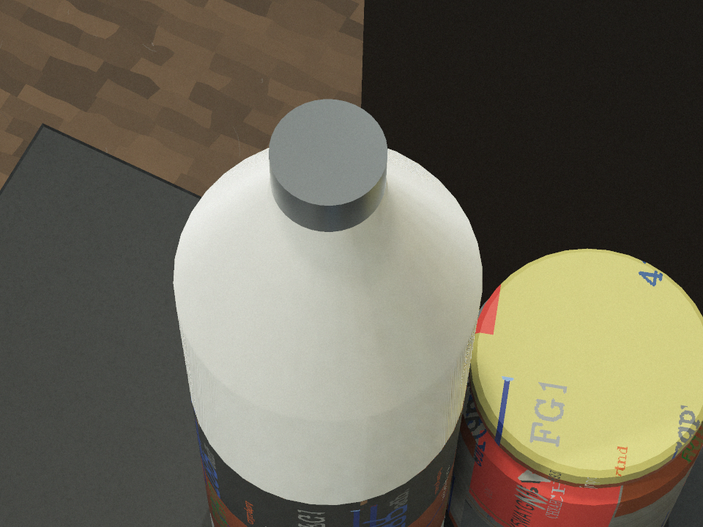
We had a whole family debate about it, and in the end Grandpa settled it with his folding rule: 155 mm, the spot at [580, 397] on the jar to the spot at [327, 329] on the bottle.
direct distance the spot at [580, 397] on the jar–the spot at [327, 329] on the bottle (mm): 155
